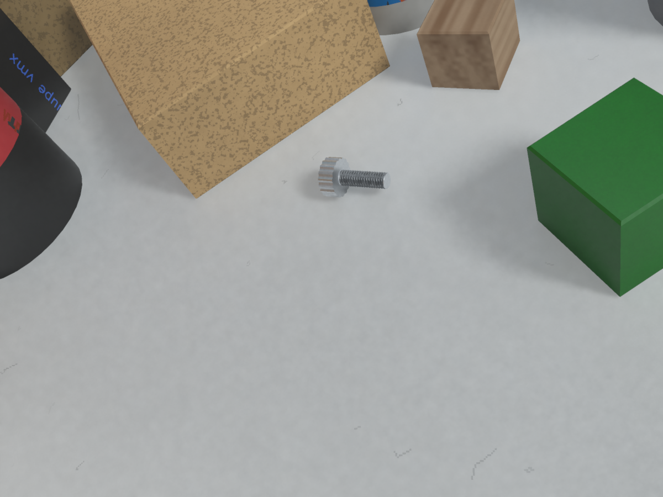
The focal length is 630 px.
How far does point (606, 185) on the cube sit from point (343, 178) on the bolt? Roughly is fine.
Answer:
10 centimetres
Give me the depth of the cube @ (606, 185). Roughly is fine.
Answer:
16 centimetres
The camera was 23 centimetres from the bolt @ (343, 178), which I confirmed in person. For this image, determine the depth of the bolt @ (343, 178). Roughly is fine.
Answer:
23 centimetres
